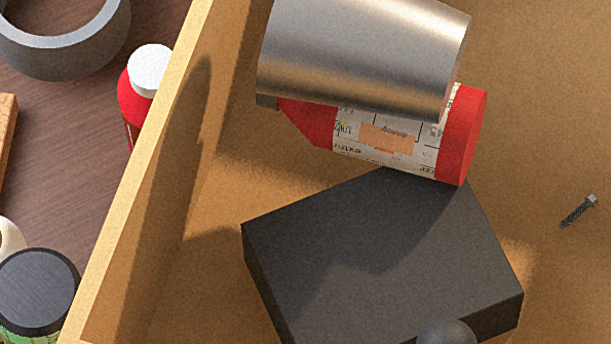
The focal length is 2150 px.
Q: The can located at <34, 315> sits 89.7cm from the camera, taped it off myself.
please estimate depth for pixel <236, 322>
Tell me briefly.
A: That's 100cm.
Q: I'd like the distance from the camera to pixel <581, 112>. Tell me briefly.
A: It's 104.1cm away.
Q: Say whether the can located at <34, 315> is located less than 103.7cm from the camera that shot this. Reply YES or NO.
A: YES.
